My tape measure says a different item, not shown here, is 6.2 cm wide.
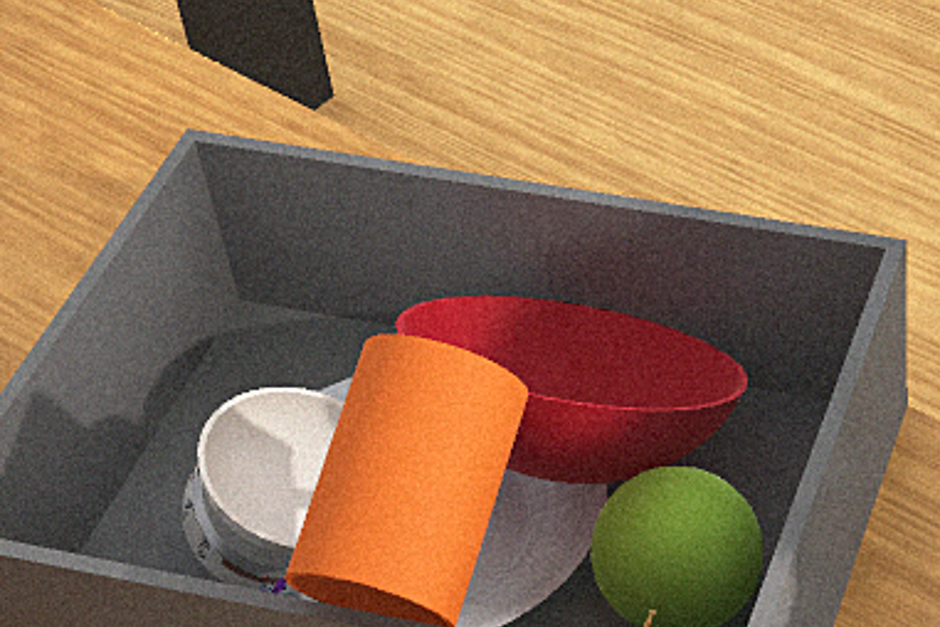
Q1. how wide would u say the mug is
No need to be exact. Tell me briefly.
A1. Probably around 7 cm.

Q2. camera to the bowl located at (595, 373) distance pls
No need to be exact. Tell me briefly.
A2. It's 126 cm away.

